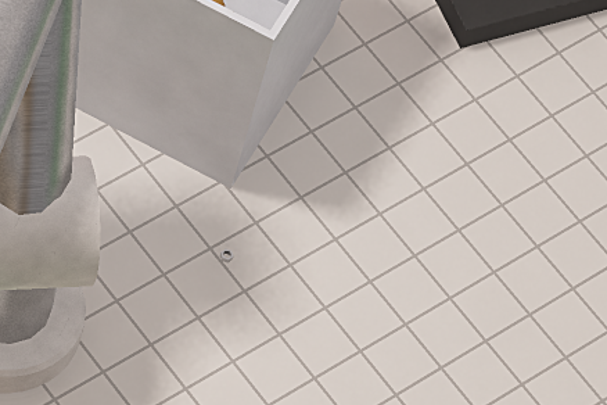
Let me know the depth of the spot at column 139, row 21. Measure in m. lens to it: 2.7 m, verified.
2.7 m

